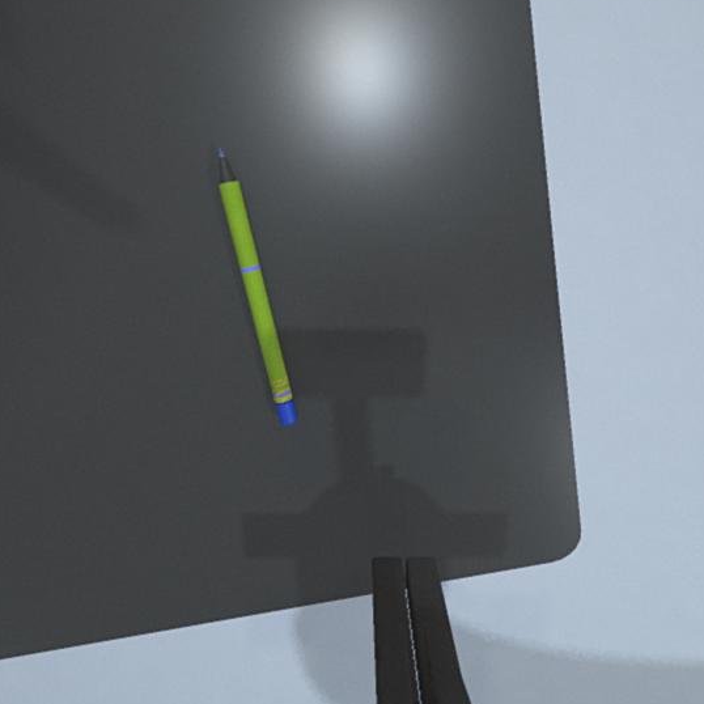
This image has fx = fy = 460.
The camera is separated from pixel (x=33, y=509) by 22 centimeters.
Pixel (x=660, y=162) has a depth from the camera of 17 centimeters.
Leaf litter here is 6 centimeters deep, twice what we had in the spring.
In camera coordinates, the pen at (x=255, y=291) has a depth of 18 centimeters.
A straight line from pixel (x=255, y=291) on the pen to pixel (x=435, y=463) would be 11 centimeters long.
